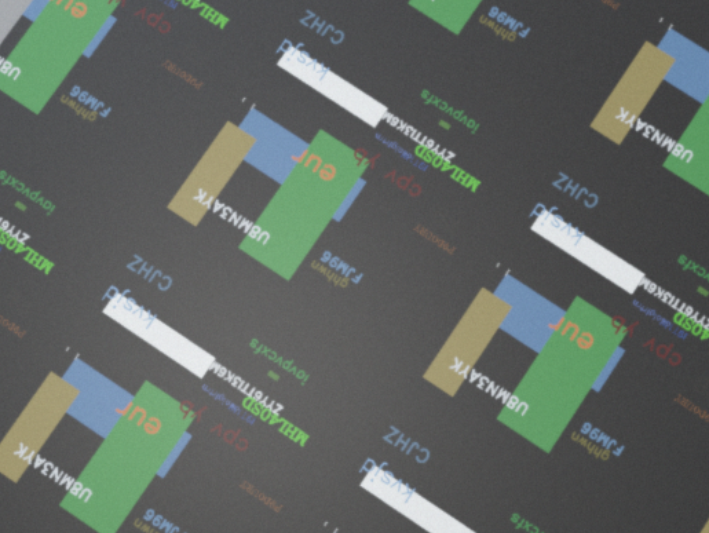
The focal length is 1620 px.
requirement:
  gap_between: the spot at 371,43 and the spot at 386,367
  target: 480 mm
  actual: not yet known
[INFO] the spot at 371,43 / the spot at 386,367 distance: 60 mm
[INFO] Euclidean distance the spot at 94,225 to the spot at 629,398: 101 mm
